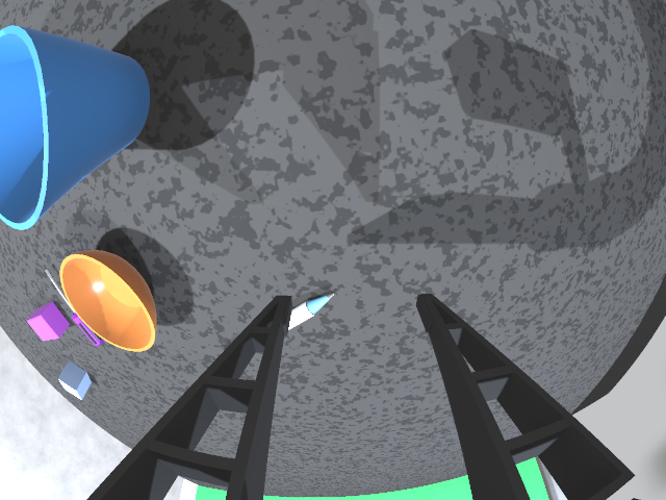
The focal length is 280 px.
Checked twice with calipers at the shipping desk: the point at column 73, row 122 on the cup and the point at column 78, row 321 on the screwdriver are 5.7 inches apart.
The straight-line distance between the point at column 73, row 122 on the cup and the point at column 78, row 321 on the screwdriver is 5.7 inches.
